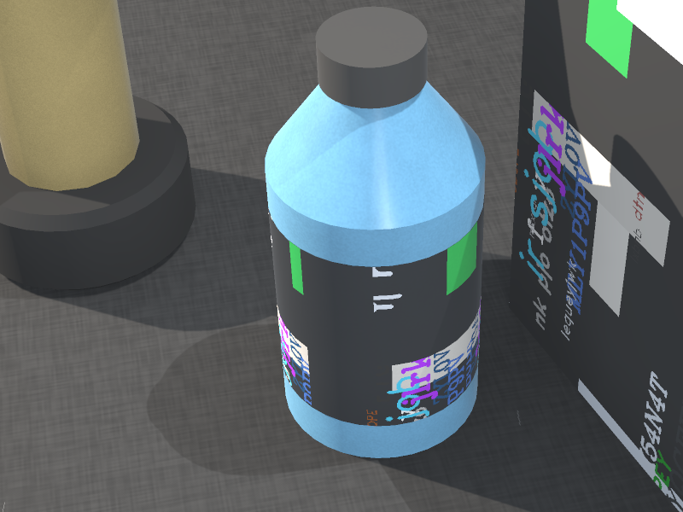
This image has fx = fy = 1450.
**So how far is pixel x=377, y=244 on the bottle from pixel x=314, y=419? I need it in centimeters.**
8.2 cm.

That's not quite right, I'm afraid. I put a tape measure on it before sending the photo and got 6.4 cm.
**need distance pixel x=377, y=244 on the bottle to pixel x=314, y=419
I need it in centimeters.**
6.4 cm.

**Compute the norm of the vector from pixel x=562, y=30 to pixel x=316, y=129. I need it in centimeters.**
5.9 cm.

